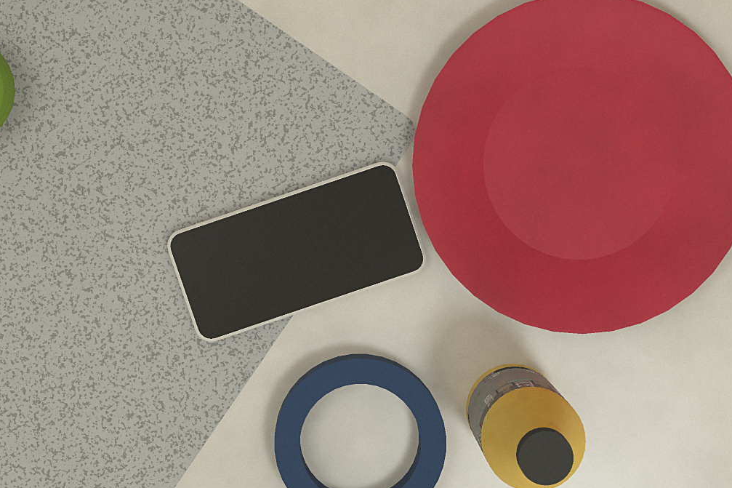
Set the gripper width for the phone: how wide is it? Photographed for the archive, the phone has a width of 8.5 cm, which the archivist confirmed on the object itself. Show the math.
Real size = 8.5 cm (given)
There's nothing to calculate: the width is 8.5 cm.
